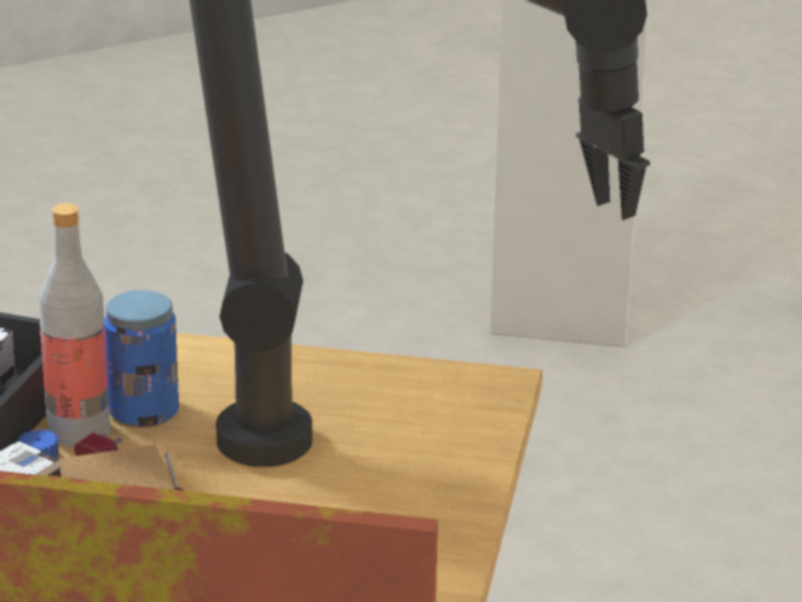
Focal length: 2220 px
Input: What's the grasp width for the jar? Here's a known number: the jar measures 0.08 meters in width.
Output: 0.08 meters
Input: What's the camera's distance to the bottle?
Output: 2.47 meters
